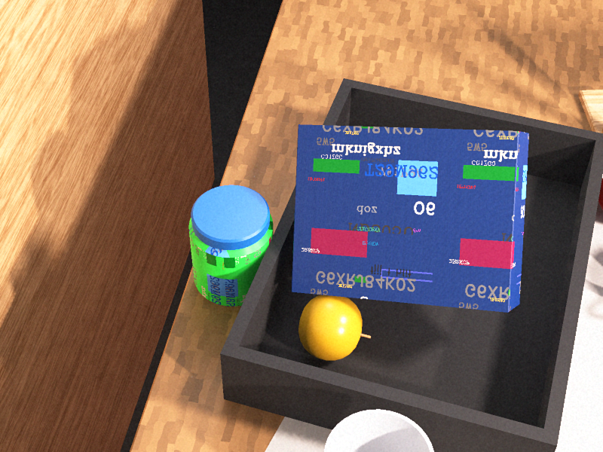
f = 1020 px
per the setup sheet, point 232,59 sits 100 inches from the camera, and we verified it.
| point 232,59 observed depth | 100 inches |
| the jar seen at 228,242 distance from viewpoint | 37.5 inches |
